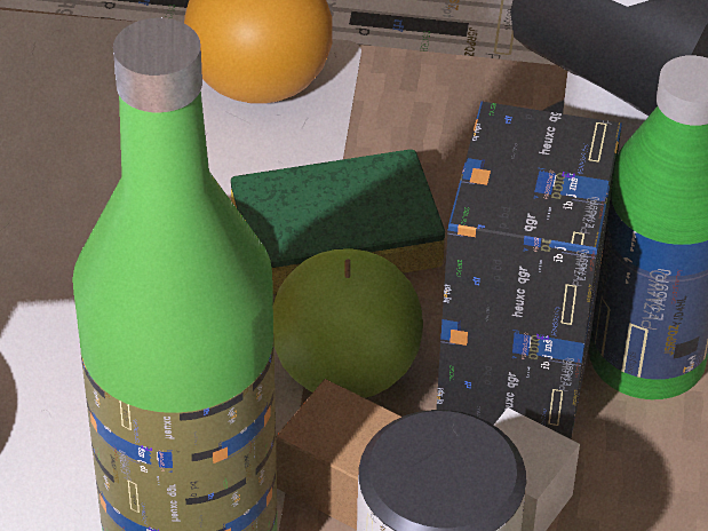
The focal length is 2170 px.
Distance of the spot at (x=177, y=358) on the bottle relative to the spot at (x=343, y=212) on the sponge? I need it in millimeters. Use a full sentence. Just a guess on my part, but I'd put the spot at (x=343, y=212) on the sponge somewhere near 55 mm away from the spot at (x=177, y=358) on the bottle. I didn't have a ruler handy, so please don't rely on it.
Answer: The segment joining the spot at (x=343, y=212) on the sponge and the spot at (x=177, y=358) on the bottle has a length of 286 mm.
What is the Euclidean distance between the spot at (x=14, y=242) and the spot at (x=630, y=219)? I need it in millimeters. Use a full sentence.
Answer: The distance from the spot at (x=14, y=242) to the spot at (x=630, y=219) is 325 mm.
